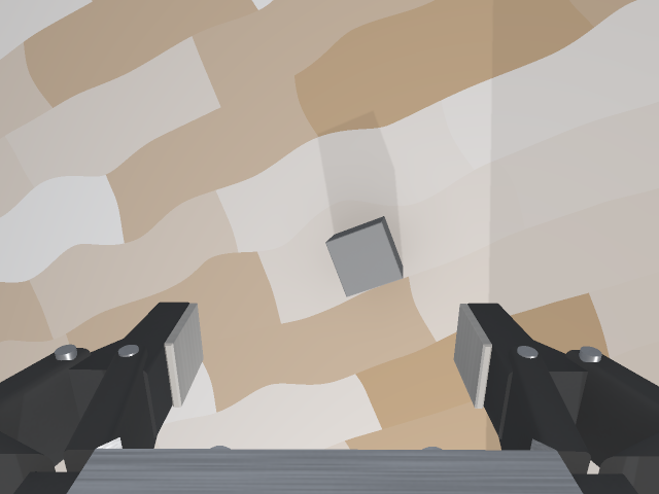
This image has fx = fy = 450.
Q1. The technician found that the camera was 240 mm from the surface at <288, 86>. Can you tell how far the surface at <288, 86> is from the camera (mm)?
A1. 240

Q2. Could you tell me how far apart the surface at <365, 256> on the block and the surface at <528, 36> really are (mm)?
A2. 132

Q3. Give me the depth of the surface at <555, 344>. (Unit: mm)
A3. 240

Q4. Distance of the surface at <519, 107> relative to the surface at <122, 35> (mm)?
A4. 216

